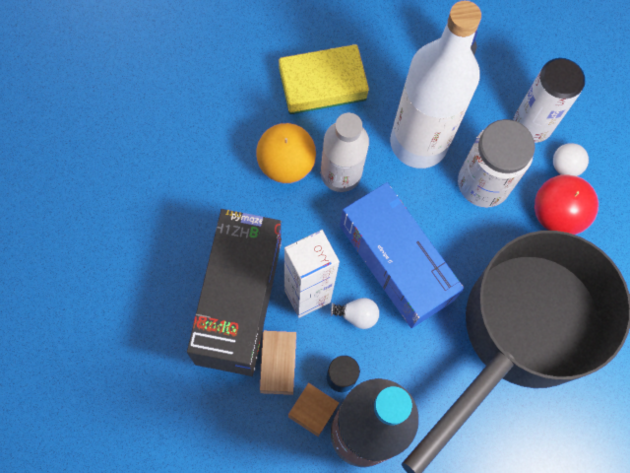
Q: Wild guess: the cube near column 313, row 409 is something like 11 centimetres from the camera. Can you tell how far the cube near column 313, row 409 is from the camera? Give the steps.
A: Physical size ≈ 4.1 cm
Endpoints: (297, 399), (328, 419)
Apparent size = √((328 - 297)² + (419 - 399)²) = 37 px
Focal length ≈ 860 px
Distance = focal length · physical size / apparent size = 860 · 4.1 / 37 = 95.3 cm
